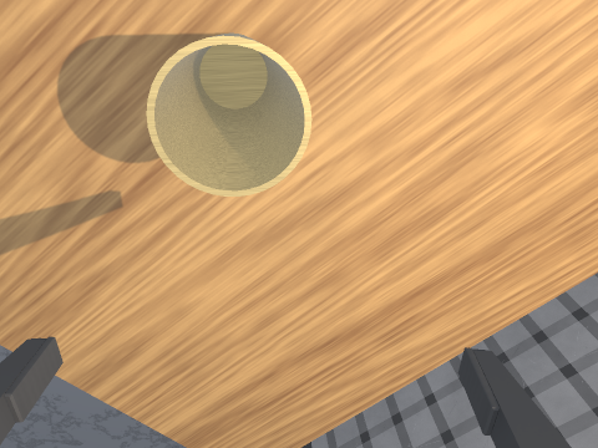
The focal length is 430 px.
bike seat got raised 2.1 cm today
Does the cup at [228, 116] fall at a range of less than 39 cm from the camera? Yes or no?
yes
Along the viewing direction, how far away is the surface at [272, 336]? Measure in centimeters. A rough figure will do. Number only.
38
